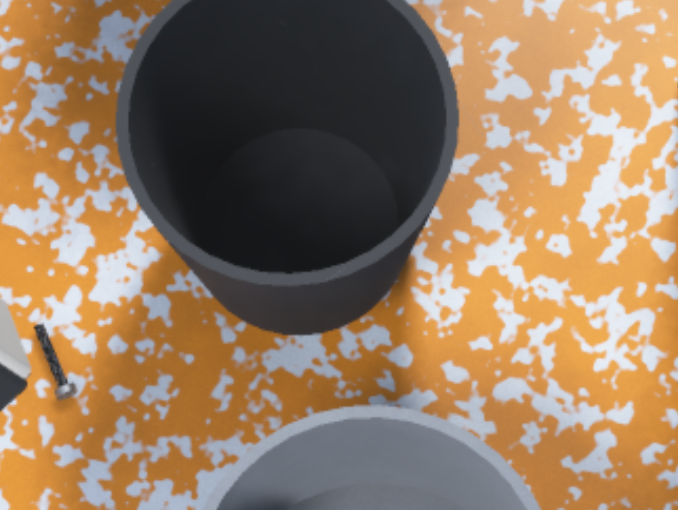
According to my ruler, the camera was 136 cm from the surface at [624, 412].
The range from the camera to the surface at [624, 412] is 136 cm.
